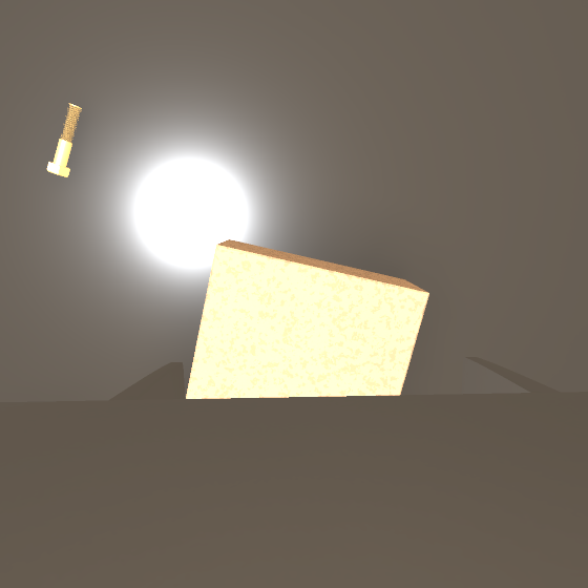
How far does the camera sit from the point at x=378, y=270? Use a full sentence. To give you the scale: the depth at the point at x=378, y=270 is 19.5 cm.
Relative to the camera, the point at x=378, y=270 sits at a depth of 19.5 cm.

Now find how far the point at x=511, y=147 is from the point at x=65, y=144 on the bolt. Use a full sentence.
The segment joining the point at x=65, y=144 on the bolt and the point at x=511, y=147 has a length of 18.7 cm.

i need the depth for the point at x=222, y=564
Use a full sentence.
The point at x=222, y=564 sits 3.1 cm from the camera.

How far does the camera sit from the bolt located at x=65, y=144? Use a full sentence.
The bolt located at x=65, y=144 is at a depth of 17.8 cm.

